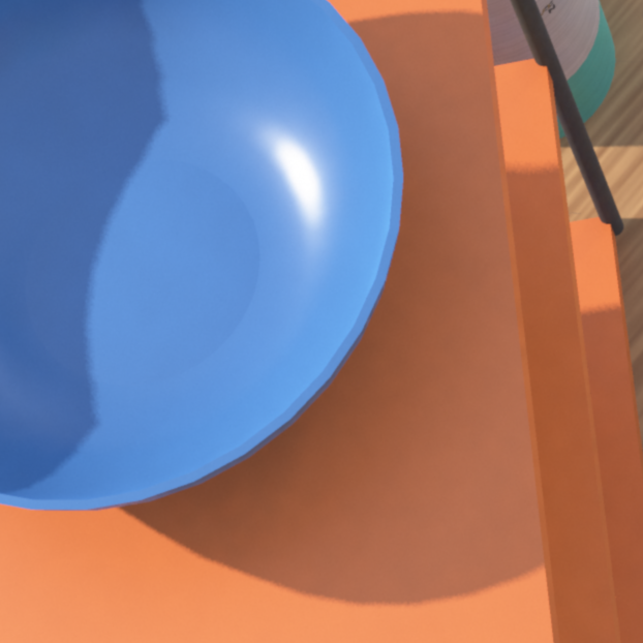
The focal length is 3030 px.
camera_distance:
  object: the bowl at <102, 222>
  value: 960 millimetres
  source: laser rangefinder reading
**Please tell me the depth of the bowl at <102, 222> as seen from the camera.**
960 millimetres

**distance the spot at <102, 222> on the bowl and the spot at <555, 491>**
194 millimetres

